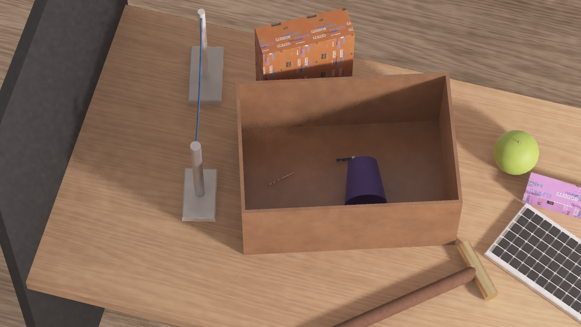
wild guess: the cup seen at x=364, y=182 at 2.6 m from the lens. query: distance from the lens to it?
3.37 m.
